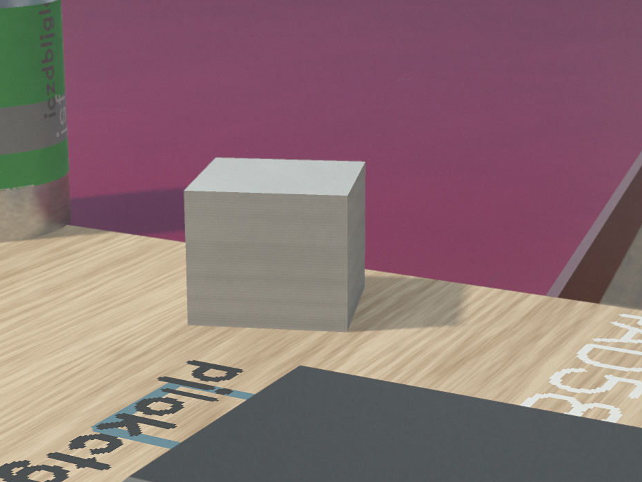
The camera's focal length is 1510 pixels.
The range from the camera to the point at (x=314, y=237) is 347mm.
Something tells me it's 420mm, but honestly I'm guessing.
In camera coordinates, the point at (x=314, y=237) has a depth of 347mm.
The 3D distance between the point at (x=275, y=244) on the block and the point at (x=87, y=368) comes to 52mm.
